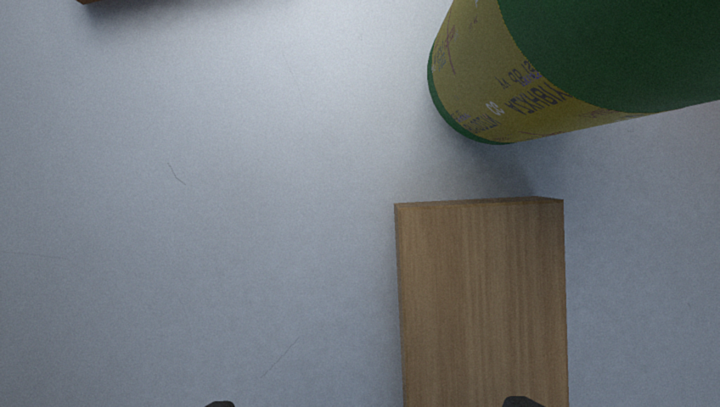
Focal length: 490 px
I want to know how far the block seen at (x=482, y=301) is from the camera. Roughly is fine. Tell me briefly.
6 in from the camera.
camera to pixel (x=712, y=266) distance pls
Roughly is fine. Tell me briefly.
7 in.
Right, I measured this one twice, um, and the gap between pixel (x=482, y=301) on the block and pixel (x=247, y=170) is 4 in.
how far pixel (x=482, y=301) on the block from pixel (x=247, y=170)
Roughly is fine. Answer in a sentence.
It's 4 in, as stated.
